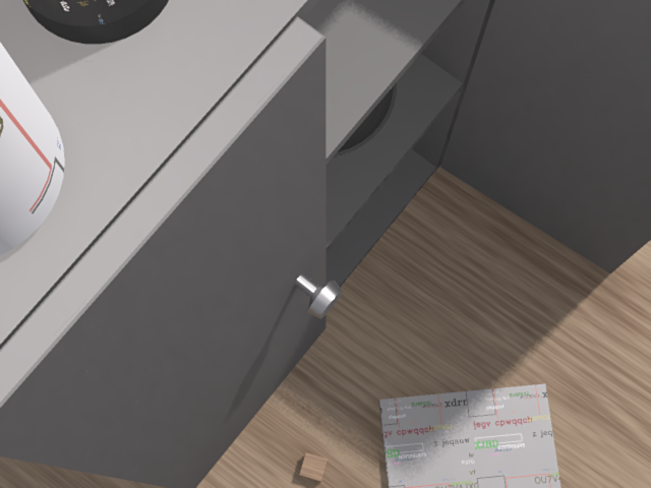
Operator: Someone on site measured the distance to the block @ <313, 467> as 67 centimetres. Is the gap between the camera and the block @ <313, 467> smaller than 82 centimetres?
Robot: yep
